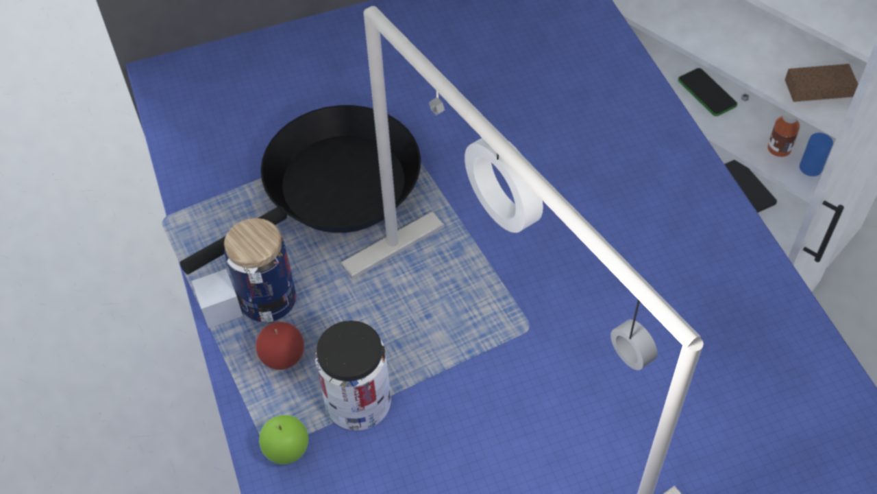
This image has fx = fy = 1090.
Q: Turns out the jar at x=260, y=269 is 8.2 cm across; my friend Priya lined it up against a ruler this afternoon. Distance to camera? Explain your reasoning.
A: Actual size = 8.2 cm, as given
Endpoints: (232, 278), (288, 261)
Size in pixels = √((288 - 232)² + (278 - 261)²) = 59 px
Distance = focal length · actual size / size in pixels = 1090 · 8.2 / 59 = 151.5 cm
